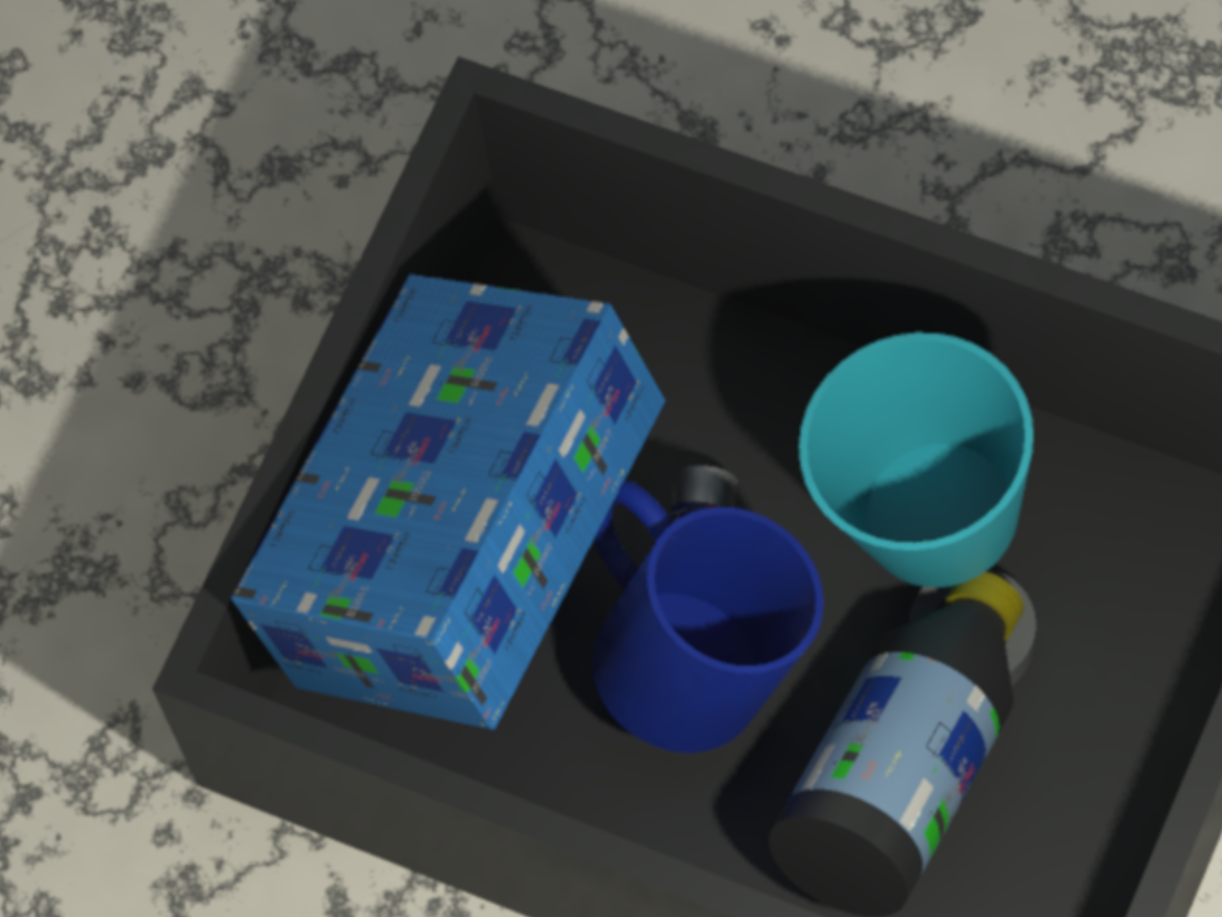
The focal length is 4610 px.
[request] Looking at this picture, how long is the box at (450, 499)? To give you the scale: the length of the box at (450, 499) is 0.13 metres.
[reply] It's 0.13 metres long.
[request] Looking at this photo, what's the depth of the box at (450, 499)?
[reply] The camera is 1.29 metres from the box at (450, 499).
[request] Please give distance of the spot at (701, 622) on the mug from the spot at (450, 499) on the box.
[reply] Straight line: 0.11 metres.
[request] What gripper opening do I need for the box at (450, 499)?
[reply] 0.08 metres wide.
